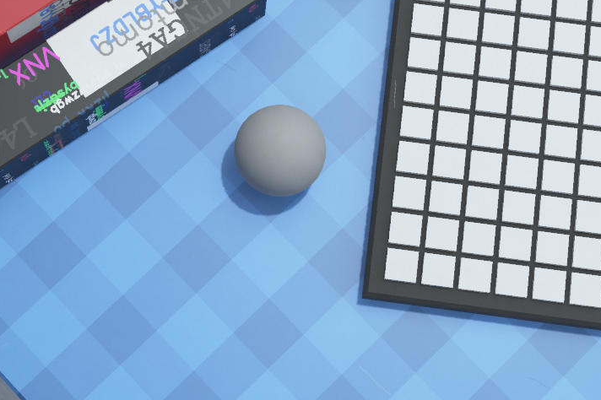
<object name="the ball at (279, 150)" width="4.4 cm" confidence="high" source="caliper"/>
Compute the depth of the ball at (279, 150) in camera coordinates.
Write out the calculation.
Physical size ≈ 4.4 cm (from the question)
Edges: (234, 150), (325, 150)
Apparent size = 325 - 234 = 91 px
Focal length ≈ 1710 px
Distance from the camera = focal length × physical size / apparent size = 1710 × 4.4 / 91 = 82.7 cm
